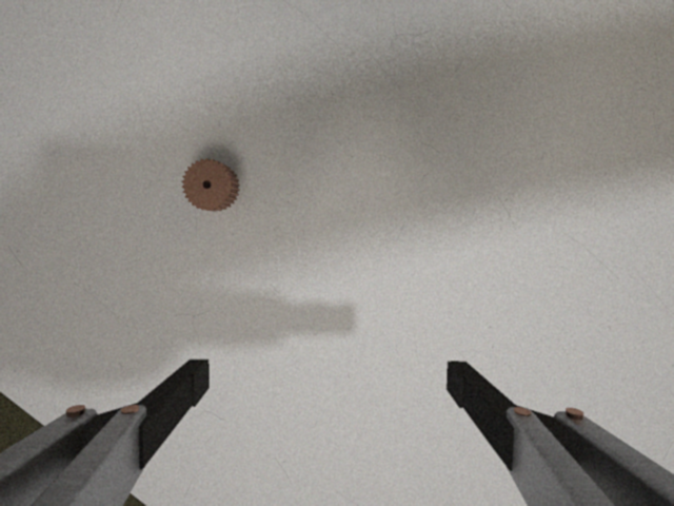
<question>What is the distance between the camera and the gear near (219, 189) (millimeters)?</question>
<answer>245 mm</answer>
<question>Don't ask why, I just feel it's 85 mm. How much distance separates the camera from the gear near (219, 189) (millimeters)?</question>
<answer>245 mm</answer>
